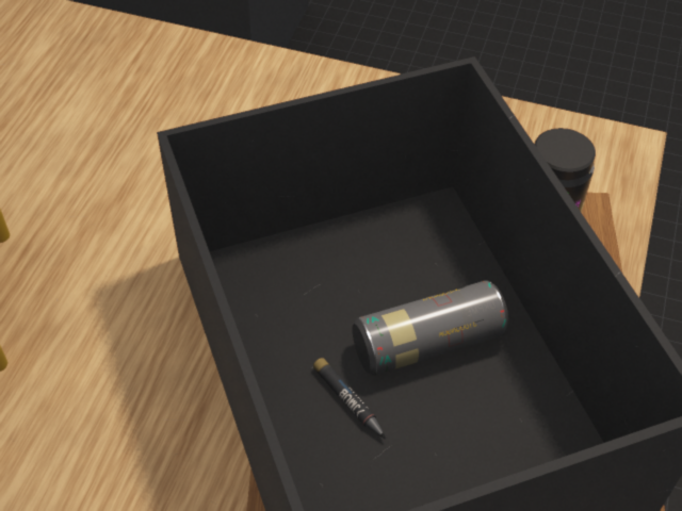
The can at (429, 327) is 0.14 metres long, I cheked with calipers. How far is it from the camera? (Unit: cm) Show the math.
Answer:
Actual size ≈ 14.0 cm (as stated)
Edge pixels: (356, 349), (506, 304)
Apparent size = √((506 - 356)² + (349 - 304)²) = 157 px
Focal length ≈ 1010 px
Distance from the camera = focal length × actual size / apparent size = 1010 × 14.0 / 157 = 90.1 cm
